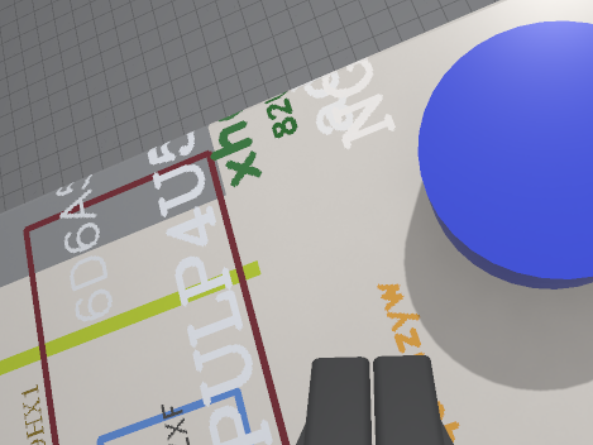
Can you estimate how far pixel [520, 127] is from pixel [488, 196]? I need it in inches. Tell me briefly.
Roughly 0.6 in.
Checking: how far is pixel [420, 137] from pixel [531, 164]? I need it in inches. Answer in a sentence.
The distance is about 0.9 in.
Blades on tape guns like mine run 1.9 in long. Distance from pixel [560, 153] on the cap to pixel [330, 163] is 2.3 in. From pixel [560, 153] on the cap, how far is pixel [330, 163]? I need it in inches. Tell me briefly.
2.3 in
